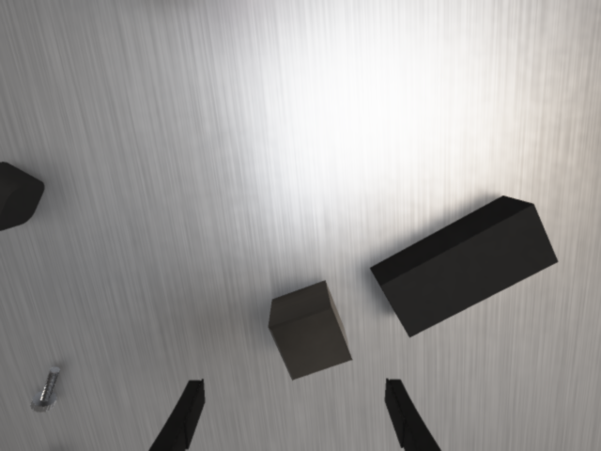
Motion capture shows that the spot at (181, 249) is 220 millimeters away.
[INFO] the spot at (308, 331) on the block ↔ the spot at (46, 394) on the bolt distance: 189 millimeters.
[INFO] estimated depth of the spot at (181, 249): 220 millimeters.
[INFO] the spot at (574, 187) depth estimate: 214 millimeters.
